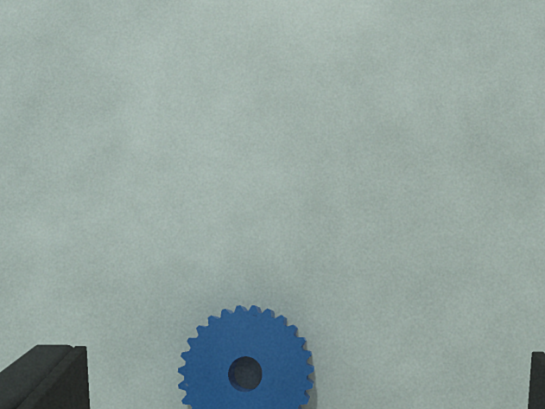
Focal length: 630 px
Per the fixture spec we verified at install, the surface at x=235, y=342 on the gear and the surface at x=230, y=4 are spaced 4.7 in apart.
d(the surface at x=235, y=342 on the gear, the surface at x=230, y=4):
4.7 in
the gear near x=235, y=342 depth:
7.5 in
